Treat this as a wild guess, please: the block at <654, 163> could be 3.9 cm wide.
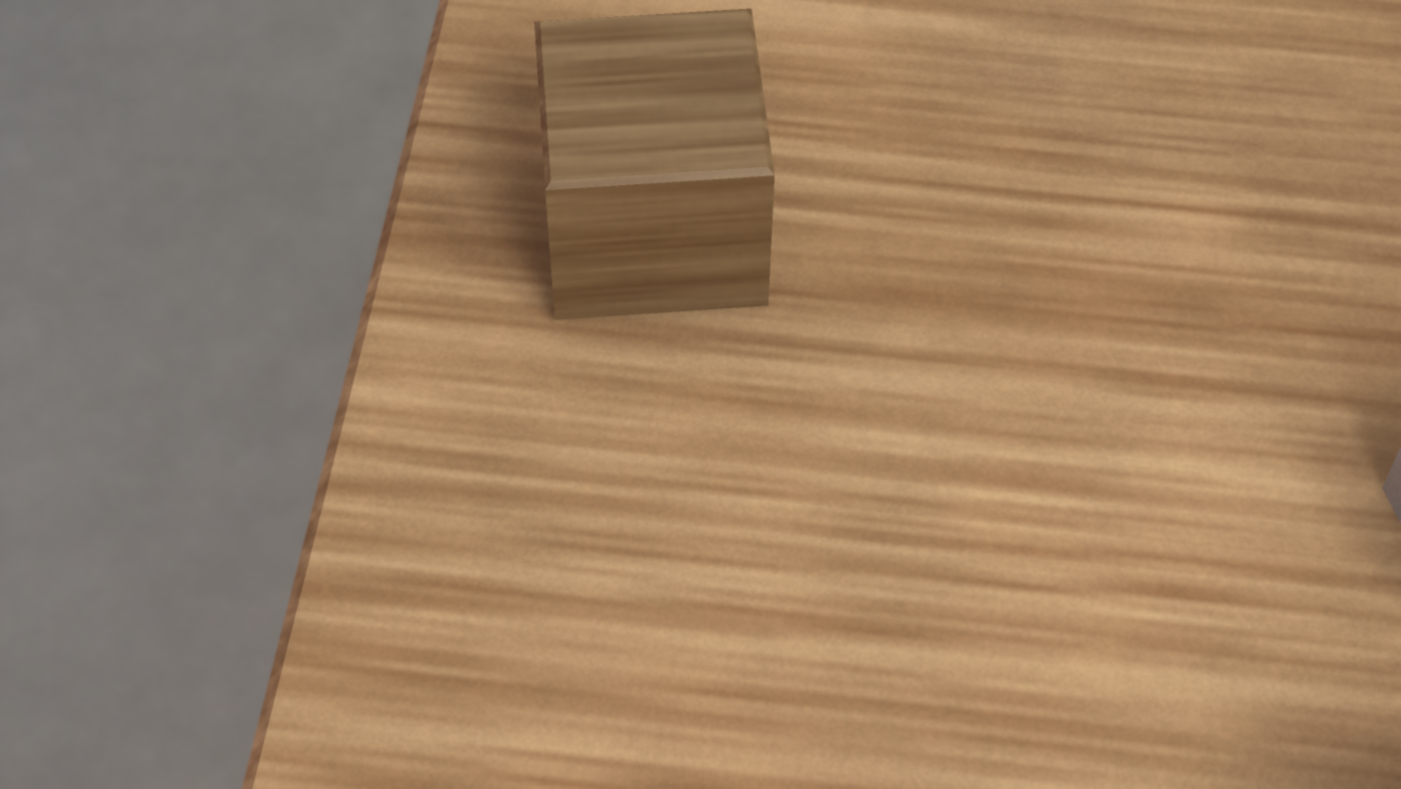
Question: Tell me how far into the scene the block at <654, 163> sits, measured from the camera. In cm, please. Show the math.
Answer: True span ~ 3.3 cm
Opposite edges: (545, 170), (770, 155)
Span in the image = sqrt((770 - 545)**2 + (170 - 155)**2) = 225 px
Focal length ~ 2370 px
Distance from the camera = focal length * true span / span in the image = 2370 * 3.3 / 225 = 34.8 cm
